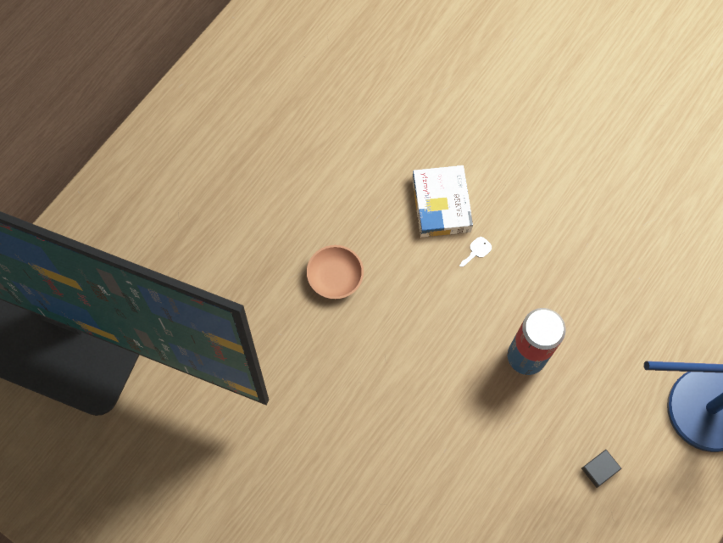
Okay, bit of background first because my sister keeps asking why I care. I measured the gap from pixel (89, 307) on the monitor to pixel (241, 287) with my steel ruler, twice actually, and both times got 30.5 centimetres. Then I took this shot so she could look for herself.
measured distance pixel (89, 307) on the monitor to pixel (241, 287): 30.5 centimetres
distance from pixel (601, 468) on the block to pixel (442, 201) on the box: 41.3 centimetres
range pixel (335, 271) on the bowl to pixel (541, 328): 30.7 centimetres
